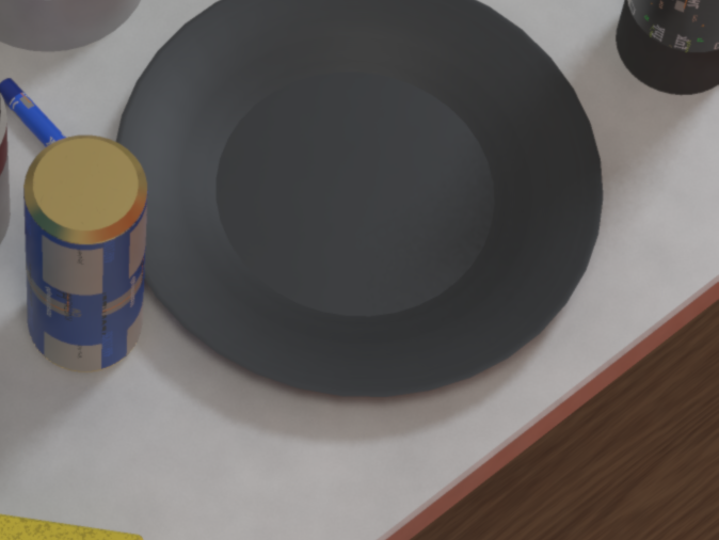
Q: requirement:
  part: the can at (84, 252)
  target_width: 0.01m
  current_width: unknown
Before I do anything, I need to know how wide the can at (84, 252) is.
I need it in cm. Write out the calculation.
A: Depth ~ 140.3 cm
Edges: (26, 253), (144, 253)
Apparent size = 144 - 26 = 118 px
Focal length ~ 3230 px
Physical size = depth * apparent size / focal length = 140.3 * 118 / 3230 = 5.1 cm
